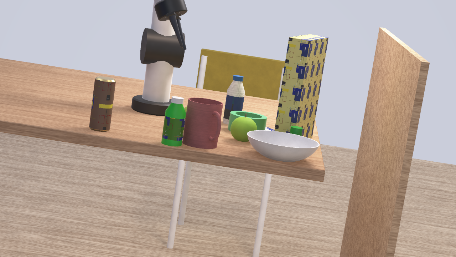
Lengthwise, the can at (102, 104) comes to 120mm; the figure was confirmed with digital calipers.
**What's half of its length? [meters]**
0.06 meters

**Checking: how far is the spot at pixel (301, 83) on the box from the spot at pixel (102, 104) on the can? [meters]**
0.46 meters

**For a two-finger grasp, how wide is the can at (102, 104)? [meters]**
0.05 meters

